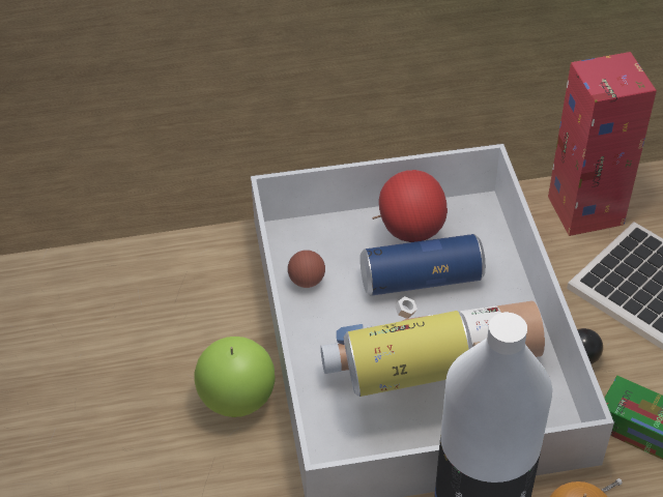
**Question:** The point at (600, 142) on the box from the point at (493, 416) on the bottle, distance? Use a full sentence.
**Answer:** A string stretched from the point at (600, 142) on the box to the point at (493, 416) on the bottle would measure 18.3in.

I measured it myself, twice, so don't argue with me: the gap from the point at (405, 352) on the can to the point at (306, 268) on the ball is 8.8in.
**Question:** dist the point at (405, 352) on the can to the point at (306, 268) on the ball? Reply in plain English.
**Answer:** Straight-line distance, the point at (405, 352) on the can to the point at (306, 268) on the ball: 8.8in.

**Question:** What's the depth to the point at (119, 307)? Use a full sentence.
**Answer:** The point at (119, 307) has a depth from the camera of 58.7in.

